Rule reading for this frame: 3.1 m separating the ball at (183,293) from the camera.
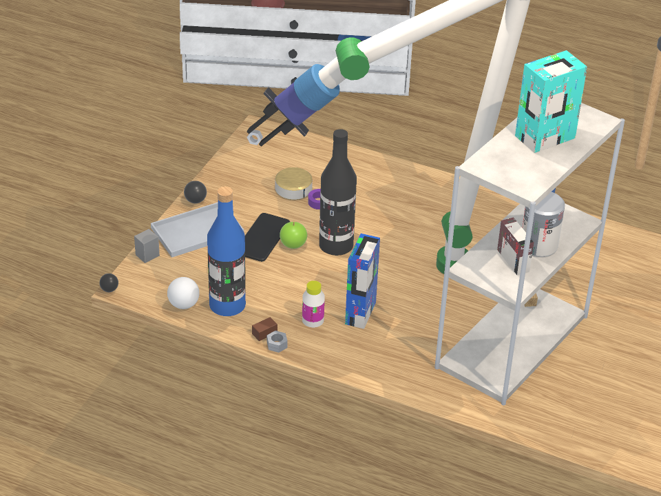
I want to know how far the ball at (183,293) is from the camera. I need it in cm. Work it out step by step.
Distance ≈ 310.0 cm (your figure)
No estimate is needed, so the answer is 310.0 cm.
